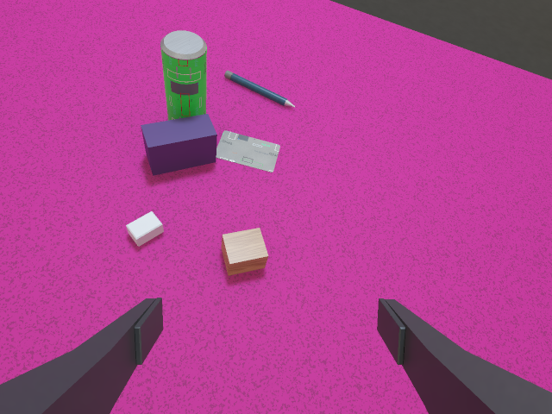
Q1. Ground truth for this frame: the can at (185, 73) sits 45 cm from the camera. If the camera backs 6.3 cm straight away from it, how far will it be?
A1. 51.3 cm

